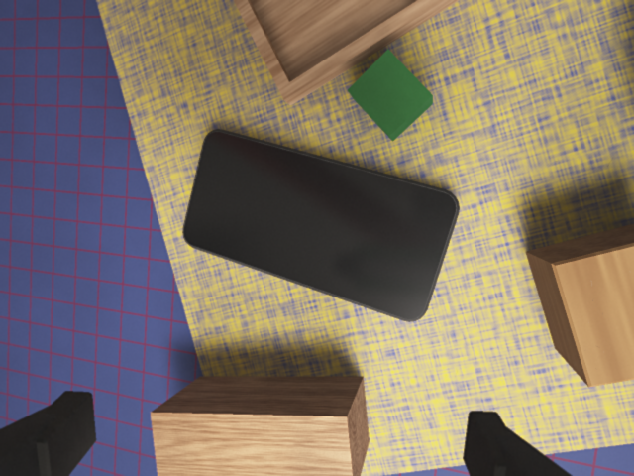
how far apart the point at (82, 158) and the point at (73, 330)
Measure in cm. 12.5 cm
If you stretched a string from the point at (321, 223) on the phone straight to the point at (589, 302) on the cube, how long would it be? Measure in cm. 13.8 cm
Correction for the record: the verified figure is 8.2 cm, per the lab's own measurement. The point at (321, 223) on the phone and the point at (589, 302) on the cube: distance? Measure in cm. 8.2 cm
